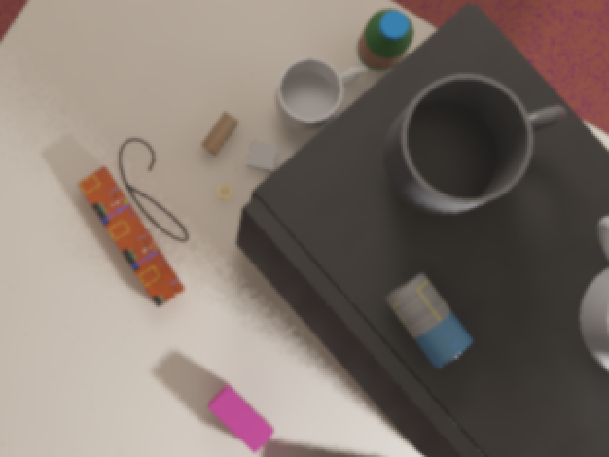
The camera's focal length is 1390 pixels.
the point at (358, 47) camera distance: 1641 mm
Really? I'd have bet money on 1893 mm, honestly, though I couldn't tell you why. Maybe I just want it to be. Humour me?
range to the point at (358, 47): 1641 mm
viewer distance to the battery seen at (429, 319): 1000 mm
